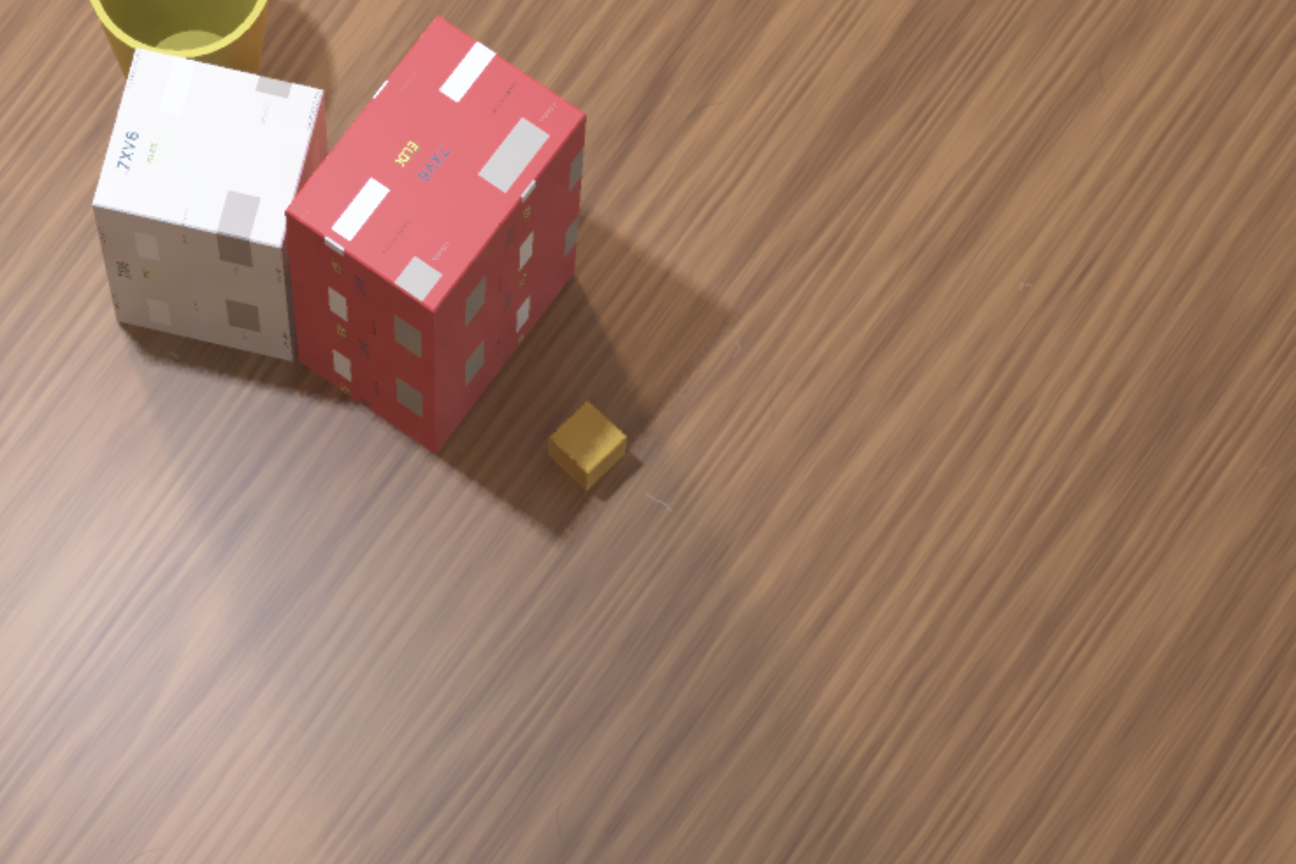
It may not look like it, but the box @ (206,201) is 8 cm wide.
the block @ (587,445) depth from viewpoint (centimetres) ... 191
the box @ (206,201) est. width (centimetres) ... 8
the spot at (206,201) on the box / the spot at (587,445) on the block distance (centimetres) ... 21
